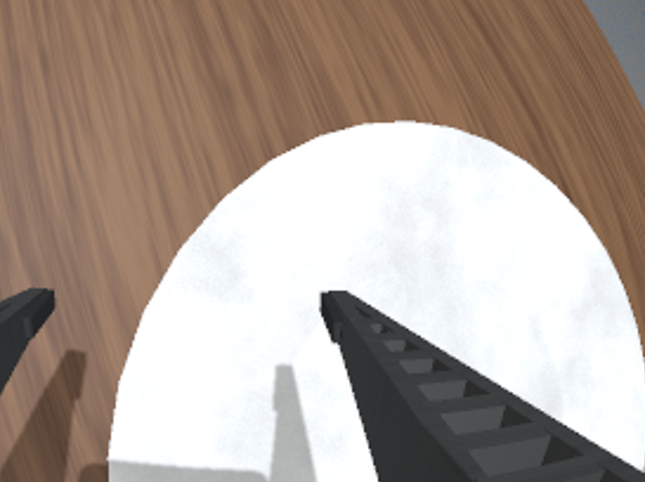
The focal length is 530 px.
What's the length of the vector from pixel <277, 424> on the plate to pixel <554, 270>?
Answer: ~150 mm
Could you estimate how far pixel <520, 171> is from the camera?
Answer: ~234 mm
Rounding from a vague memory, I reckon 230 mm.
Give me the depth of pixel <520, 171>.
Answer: ~234 mm
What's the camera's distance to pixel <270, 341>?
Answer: ~175 mm
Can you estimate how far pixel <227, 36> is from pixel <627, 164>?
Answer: ~275 mm
